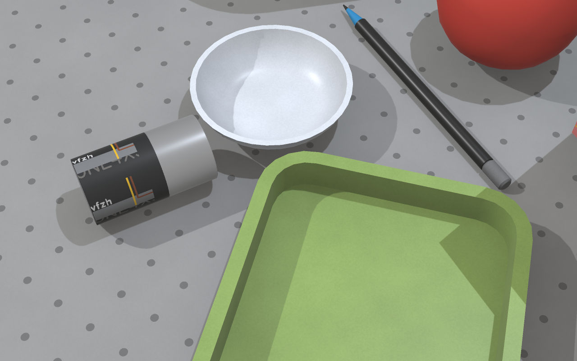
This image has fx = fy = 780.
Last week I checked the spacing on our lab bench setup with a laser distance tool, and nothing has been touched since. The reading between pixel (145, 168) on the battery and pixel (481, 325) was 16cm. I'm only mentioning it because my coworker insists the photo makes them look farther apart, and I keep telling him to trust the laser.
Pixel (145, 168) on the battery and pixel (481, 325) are 16cm apart.
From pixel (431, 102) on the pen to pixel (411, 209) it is 6.4cm.
